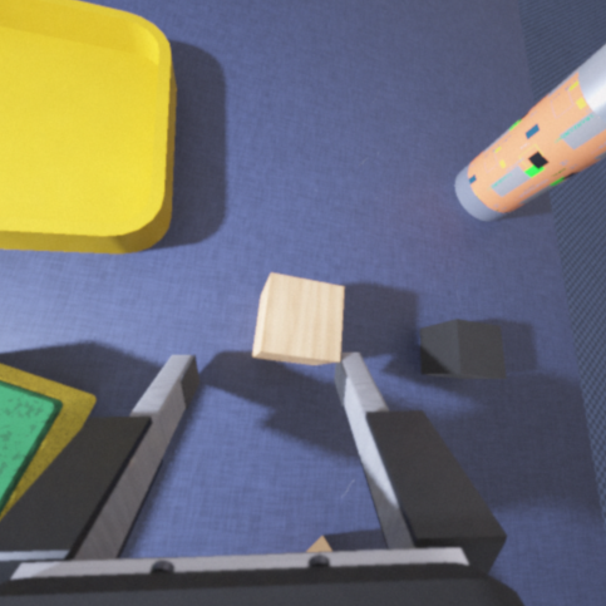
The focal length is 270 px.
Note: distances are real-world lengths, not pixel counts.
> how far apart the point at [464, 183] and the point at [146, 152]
273 millimeters
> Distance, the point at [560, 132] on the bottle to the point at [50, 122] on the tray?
346 millimeters
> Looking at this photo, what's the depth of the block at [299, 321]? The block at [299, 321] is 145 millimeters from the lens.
145 millimeters
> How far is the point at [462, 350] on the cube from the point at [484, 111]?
301 millimeters
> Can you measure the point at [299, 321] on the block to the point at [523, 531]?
234 millimeters
